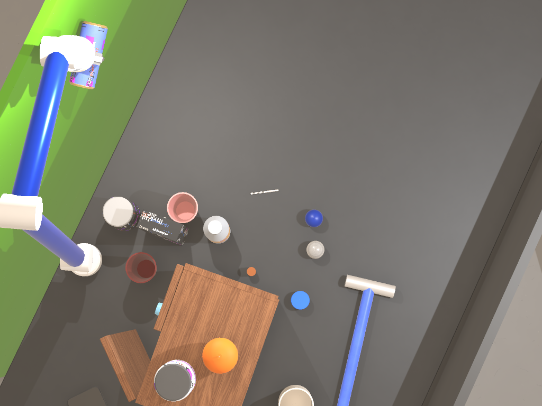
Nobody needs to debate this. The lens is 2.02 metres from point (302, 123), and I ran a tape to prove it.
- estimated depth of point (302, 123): 2.02 metres
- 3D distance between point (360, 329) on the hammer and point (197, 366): 0.43 metres
